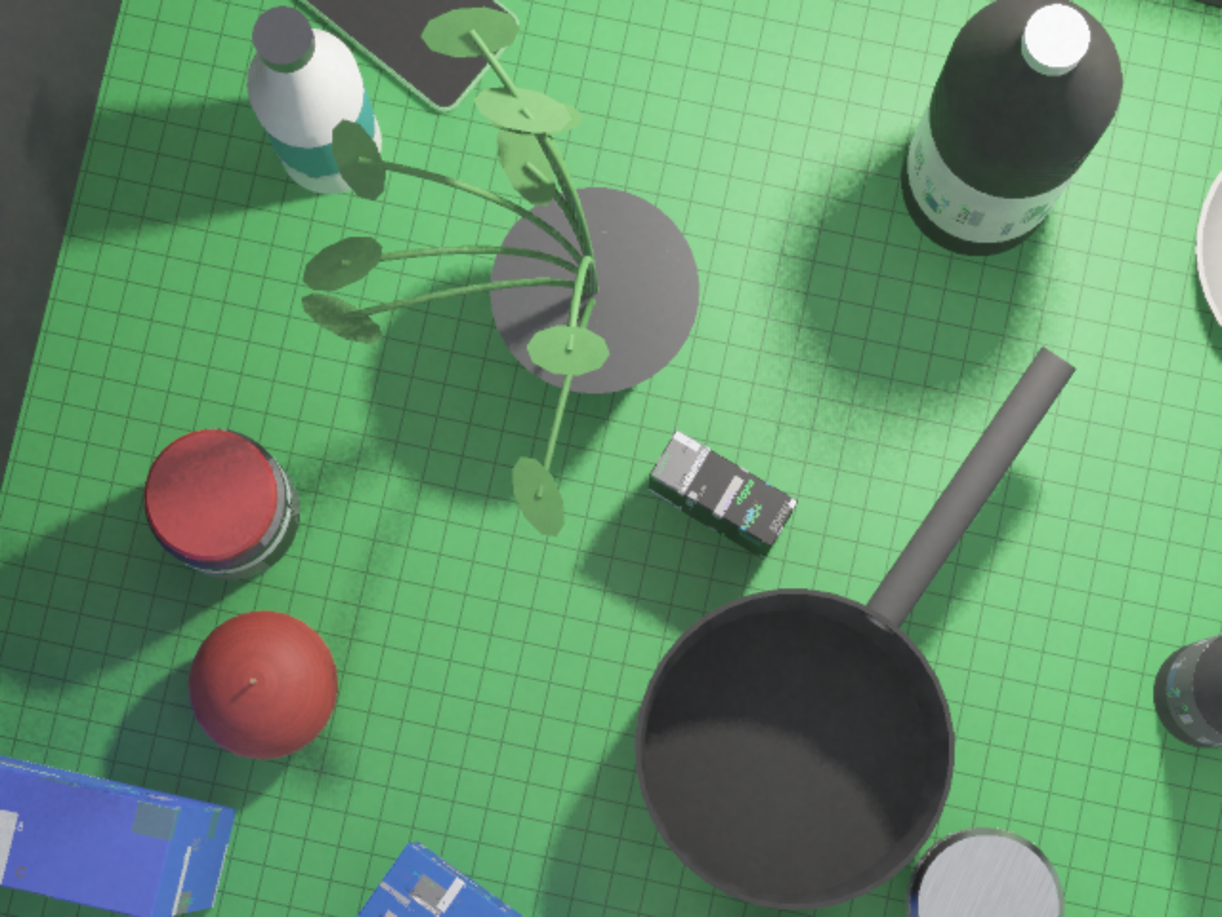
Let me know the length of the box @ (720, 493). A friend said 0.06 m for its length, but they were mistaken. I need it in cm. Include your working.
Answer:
Depth ≈ 155.2 cm
Endpoints: (658, 458), (780, 530)
Size in the image = √((780 − 658)² + (530 − 458)²) = 142 px
Focal length ≈ 2870 px
Physical size = depth × size in the image ÷ focal length = 155.2 × 142 ÷ 2870 = 7.7 cm
